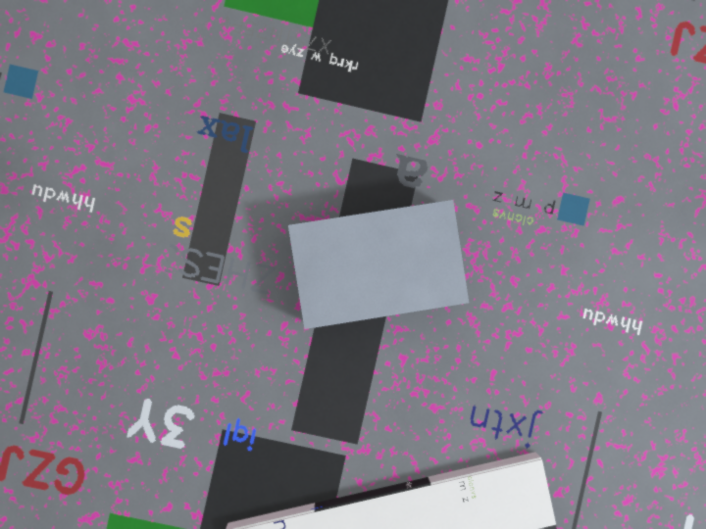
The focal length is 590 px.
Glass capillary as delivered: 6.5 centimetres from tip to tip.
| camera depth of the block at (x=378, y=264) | 29.7 centimetres |
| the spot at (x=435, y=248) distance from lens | 29.8 centimetres |
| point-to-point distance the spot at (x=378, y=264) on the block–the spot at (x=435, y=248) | 3 centimetres |
